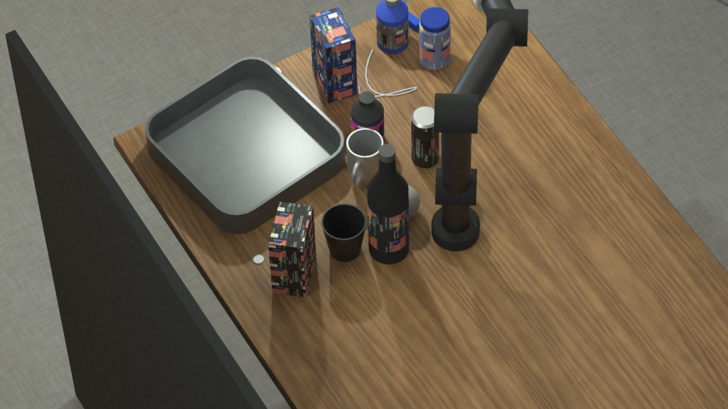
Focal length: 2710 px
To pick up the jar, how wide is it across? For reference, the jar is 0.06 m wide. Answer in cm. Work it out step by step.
Real size = 6.0 cm (given)
There's nothing to calculate: the width is 6.0 cm.
